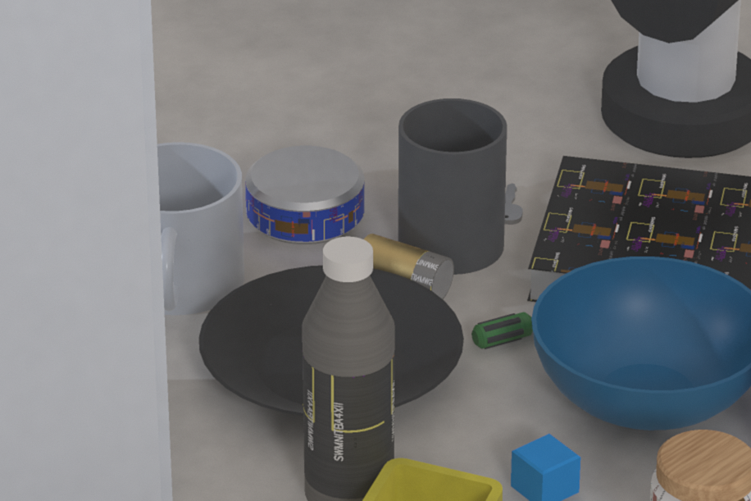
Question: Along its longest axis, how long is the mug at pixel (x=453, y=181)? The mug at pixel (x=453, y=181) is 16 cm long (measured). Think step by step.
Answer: True size = 16.0 cm (from the question)
No estimate is needed, so the answer is 16.0 cm.
